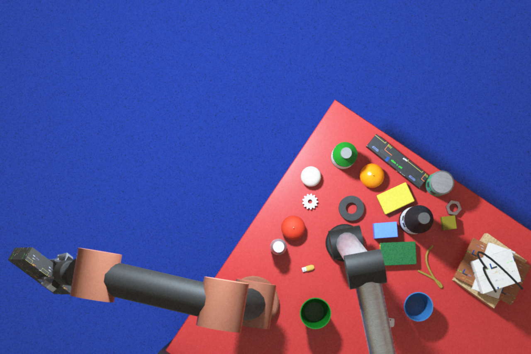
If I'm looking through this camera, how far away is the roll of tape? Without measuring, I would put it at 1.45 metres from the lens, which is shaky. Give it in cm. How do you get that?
Physical size ≈ 7.1 cm
Edges: (338, 208), (364, 208)
Size in pixels = 364 - 338 = 26 px
Focal length ≈ 1370 px
Distance from the camera = focal length * physical size / size in pixels = 1370 * 7.1 / 26 = 374.1 cm
